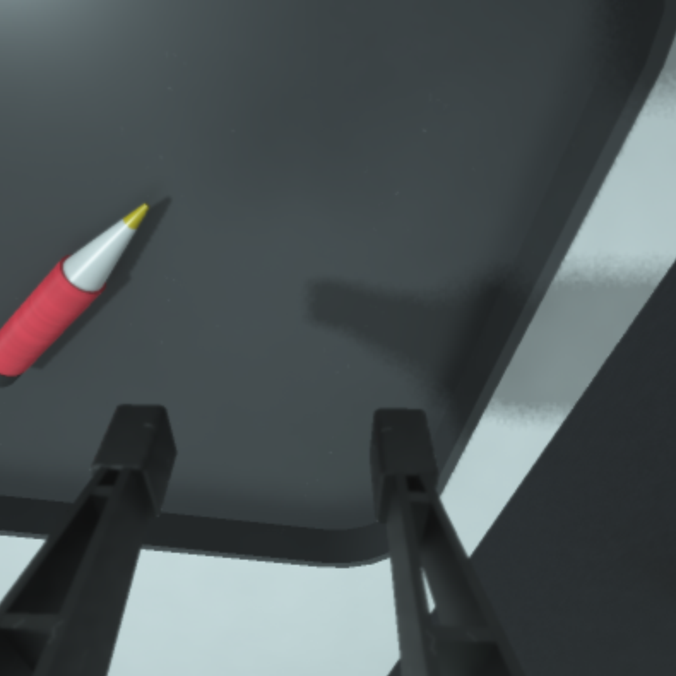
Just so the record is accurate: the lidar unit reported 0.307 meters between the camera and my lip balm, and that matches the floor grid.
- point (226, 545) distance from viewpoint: 0.241 meters
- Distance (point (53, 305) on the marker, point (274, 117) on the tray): 0.088 meters
